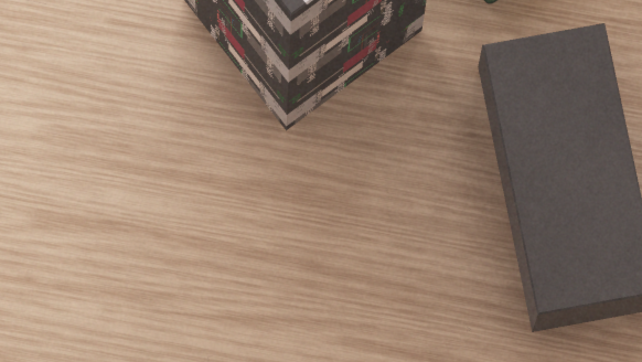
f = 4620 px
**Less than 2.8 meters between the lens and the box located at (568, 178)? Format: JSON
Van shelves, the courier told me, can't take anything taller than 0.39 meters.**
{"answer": true}

